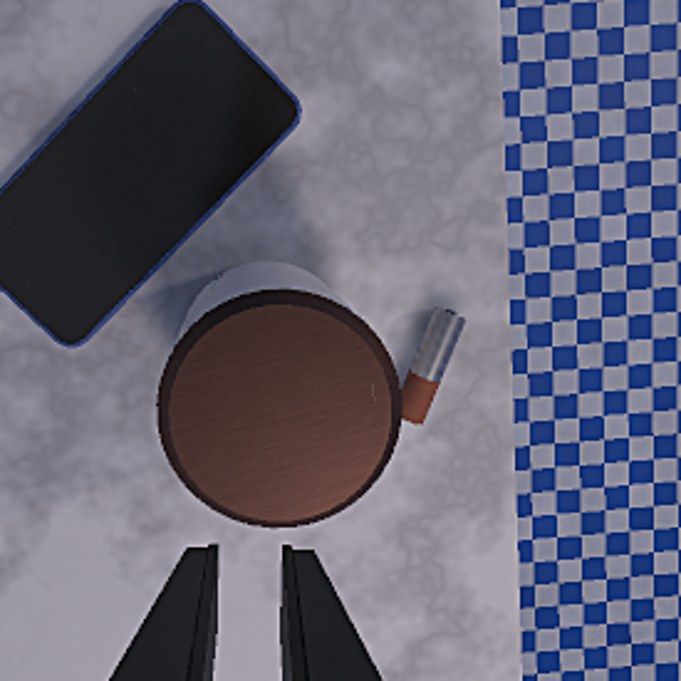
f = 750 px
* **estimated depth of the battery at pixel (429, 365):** 32.7 cm
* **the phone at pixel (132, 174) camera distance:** 30 cm
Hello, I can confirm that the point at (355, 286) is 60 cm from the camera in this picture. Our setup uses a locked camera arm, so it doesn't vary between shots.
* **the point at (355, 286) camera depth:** 60 cm
